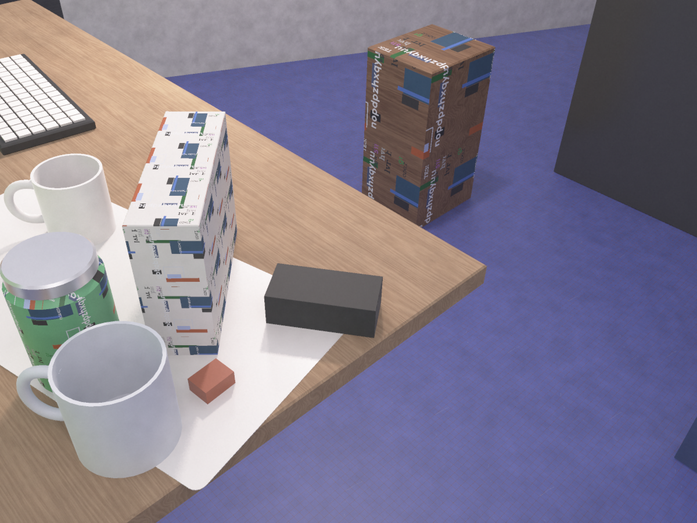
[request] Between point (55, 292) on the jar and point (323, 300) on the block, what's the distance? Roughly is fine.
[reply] 24 centimeters
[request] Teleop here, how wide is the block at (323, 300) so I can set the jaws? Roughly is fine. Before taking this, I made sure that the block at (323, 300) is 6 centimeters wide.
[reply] 6 centimeters
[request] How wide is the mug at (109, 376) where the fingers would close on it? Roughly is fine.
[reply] 9 centimeters
